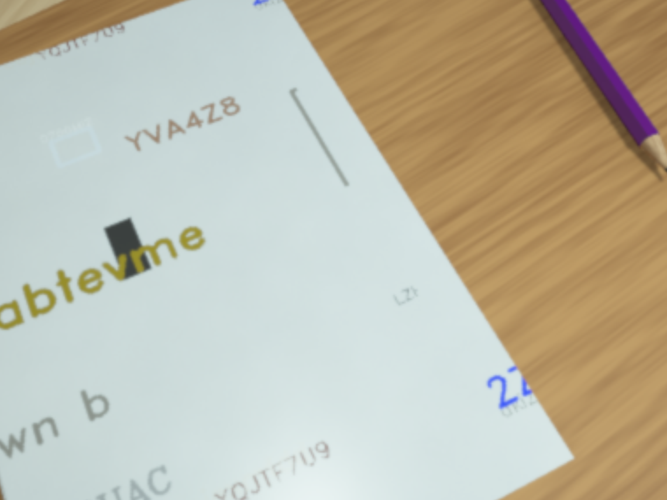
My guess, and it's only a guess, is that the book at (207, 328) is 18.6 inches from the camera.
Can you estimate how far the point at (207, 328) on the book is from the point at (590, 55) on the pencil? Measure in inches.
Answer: 7.3
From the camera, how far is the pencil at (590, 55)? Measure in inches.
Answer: 10.1
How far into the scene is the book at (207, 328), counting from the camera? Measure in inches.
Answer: 7.2
